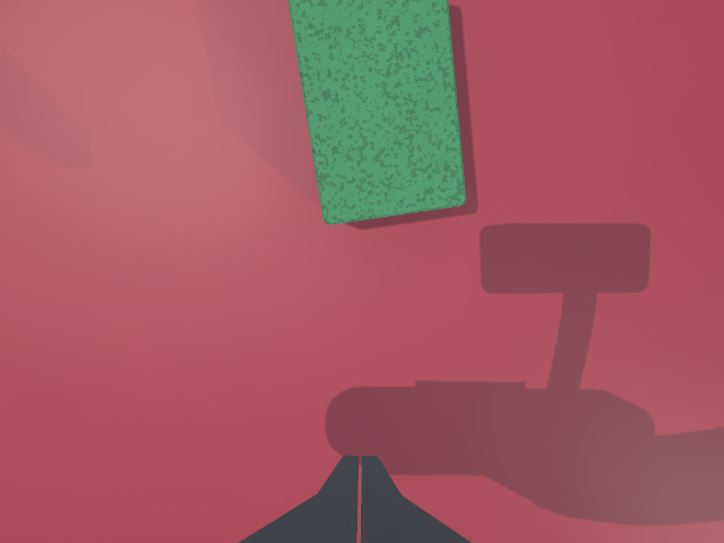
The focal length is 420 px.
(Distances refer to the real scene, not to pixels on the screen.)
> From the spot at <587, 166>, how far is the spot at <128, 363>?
I get 249 millimeters.
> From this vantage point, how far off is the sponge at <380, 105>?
Maybe 164 millimeters.
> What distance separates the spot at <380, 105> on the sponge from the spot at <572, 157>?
Approximately 102 millimeters.
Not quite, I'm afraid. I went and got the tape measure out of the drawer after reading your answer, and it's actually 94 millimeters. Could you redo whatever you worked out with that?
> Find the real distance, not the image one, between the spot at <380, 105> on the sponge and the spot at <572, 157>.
Straight line: 94 millimeters.
